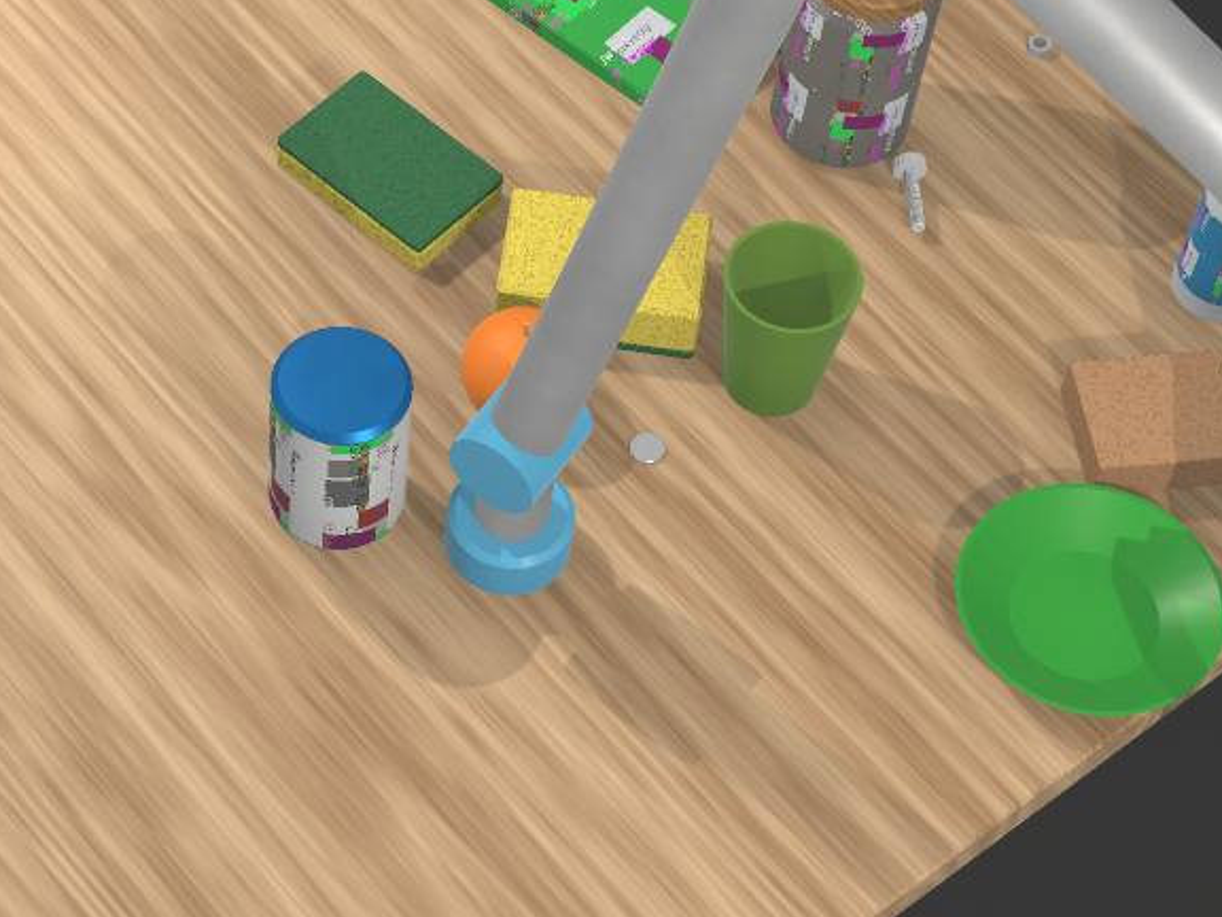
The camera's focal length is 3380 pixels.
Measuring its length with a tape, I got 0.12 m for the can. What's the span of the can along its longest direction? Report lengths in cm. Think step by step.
Real span: about 12.0 cm (as stated)
So the length is 12.0 cm.
